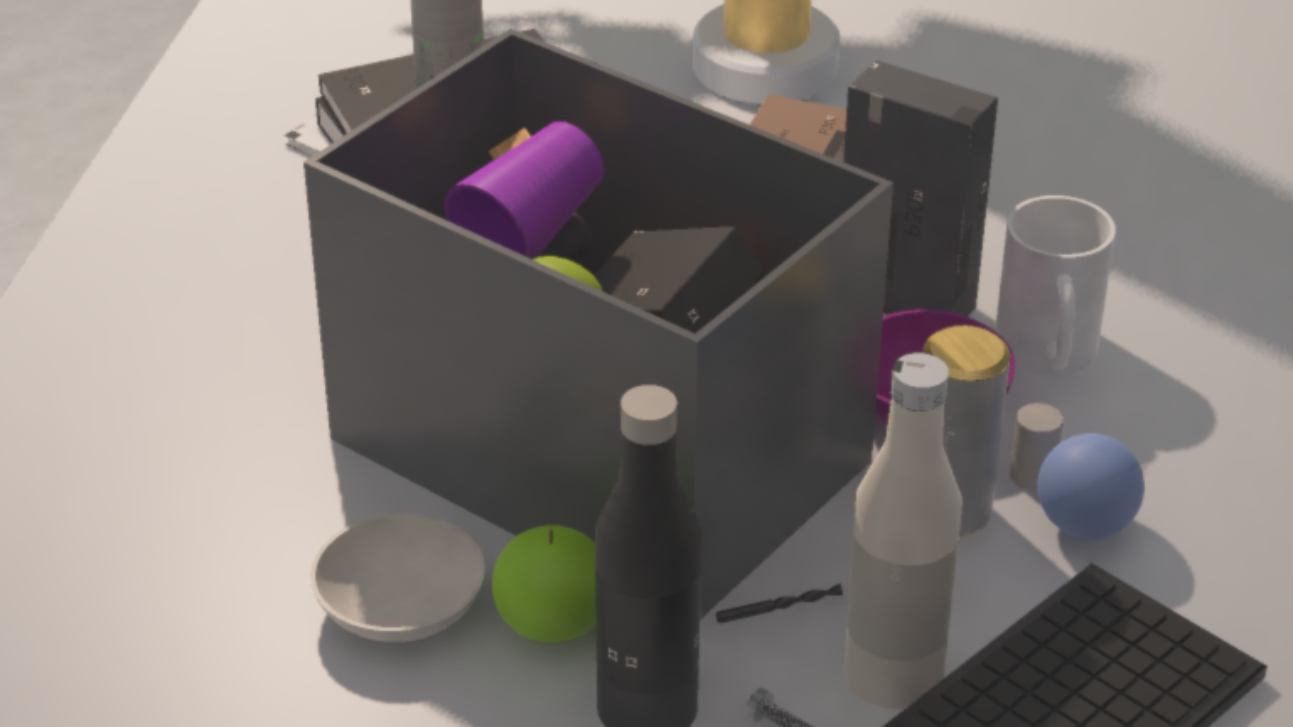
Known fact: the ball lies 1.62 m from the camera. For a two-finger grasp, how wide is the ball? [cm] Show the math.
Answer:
Depth ≈ 162.0 cm (from the question)
Edges: (1037, 486), (1143, 486)
Size in pixels = 1143 - 1037 = 106 px
Focal length ≈ 2610 px
Actual size = depth * size in pixels / focal length = 162.0 * 106 / 2610 = 6.6 cm
